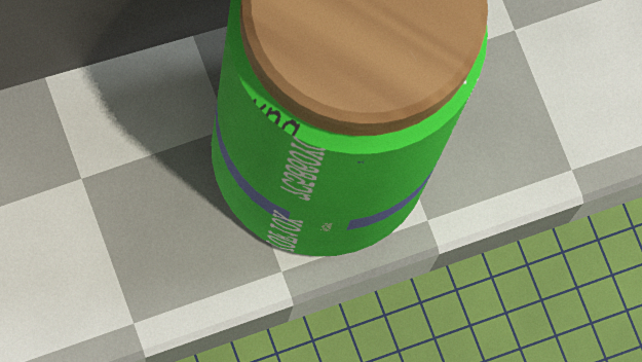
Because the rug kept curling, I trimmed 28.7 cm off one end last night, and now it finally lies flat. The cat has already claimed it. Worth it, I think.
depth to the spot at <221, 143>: 66.4 cm
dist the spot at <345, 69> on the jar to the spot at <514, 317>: 111 cm
